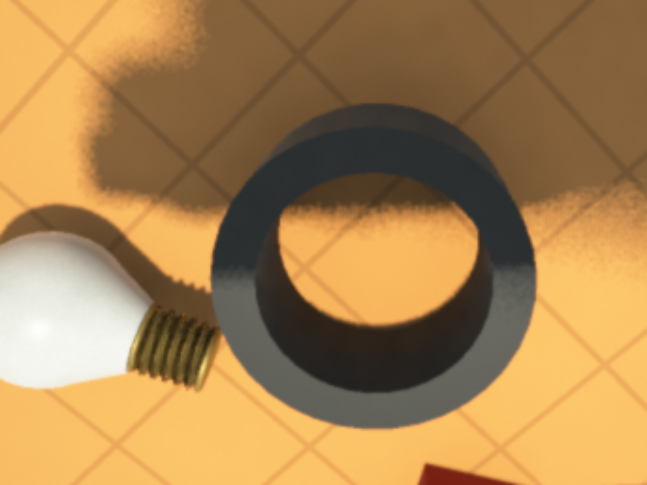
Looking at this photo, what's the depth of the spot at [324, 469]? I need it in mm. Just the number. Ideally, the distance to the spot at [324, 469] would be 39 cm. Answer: 316
